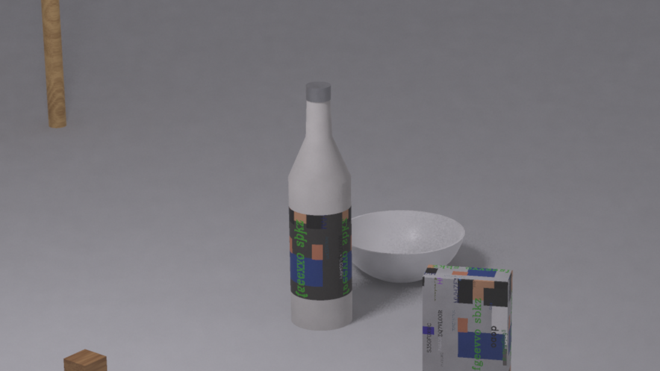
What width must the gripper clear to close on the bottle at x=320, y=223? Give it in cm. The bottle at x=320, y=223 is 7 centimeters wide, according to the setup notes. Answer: 7 centimeters
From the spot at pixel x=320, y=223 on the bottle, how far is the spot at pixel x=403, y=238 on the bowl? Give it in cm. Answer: approx. 28 centimeters
